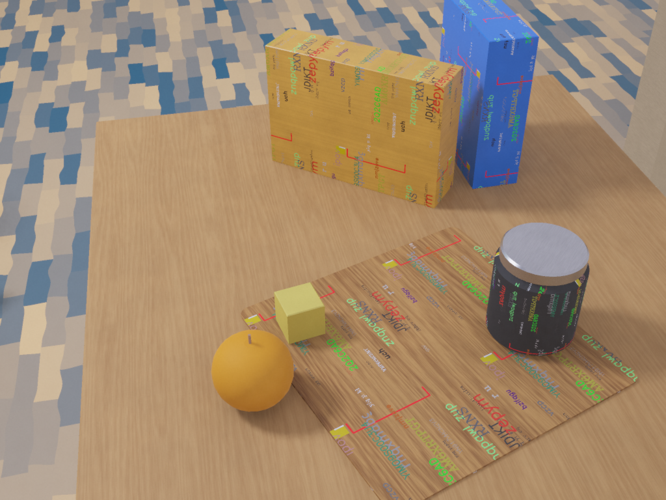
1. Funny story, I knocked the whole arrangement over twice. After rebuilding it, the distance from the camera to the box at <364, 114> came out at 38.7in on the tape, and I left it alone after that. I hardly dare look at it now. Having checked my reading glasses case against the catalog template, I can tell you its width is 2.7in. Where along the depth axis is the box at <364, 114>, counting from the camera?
38.7in
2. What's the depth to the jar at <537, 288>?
29.6in
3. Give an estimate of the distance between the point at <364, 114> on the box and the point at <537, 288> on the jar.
13.4in
